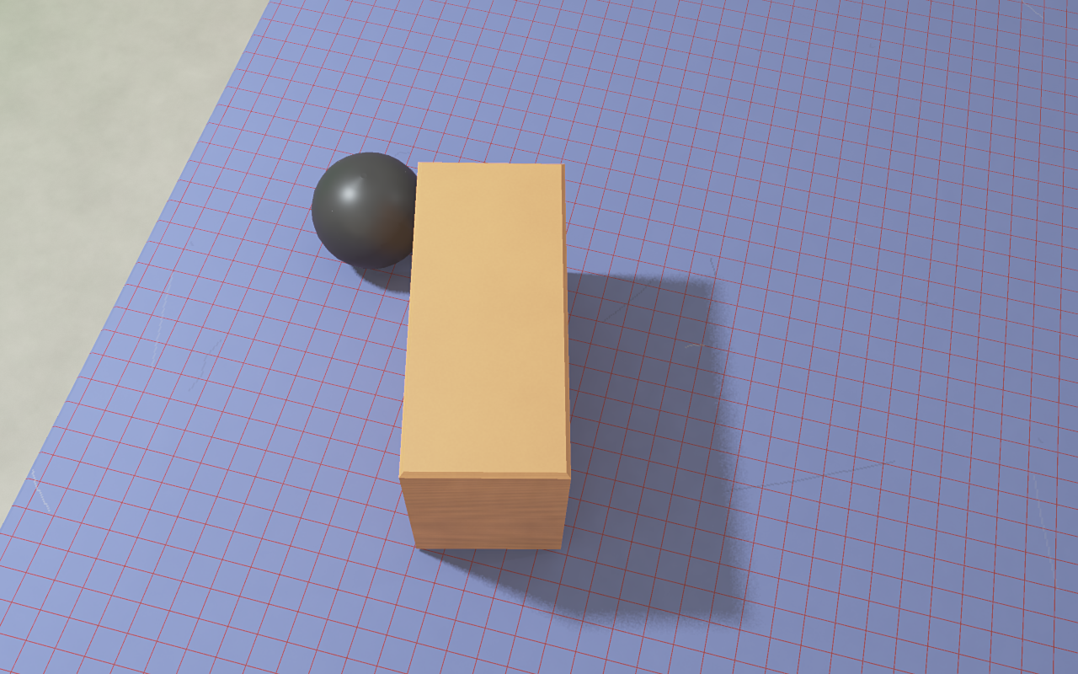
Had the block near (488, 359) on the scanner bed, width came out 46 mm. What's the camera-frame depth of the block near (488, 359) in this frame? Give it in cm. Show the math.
Actual size ≈ 4.6 cm (your figure)
Opposite edges: (406, 355), (568, 355)
Apparent size = 568 - 406 = 162 px
Focal length ≈ 1080 px
Distance = focal length · actual size / apparent size = 1080 · 4.6 / 162 = 30.7 cm
